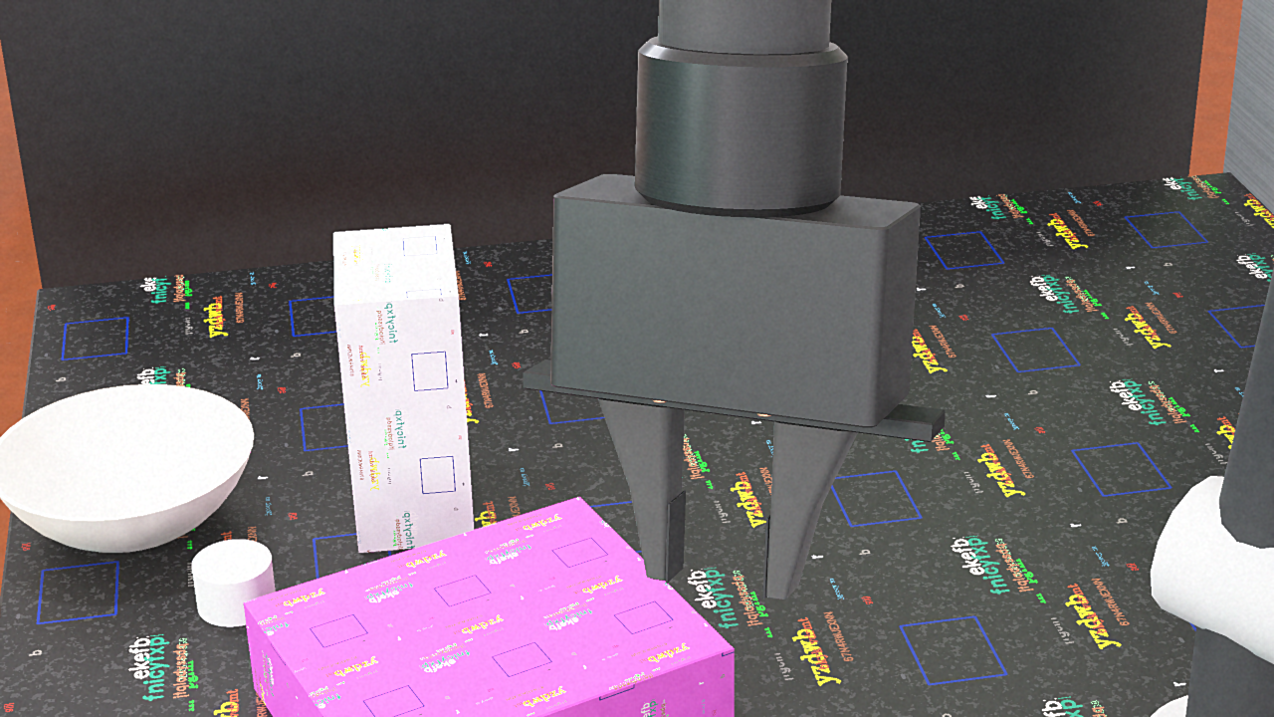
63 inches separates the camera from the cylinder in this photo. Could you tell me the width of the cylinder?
Approx. 2.2 inches.
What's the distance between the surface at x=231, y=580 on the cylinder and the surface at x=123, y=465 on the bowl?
Approx. 9.4 inches.
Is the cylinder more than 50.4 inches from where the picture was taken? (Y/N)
Y.
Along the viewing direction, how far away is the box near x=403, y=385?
Approx. 64.2 inches.
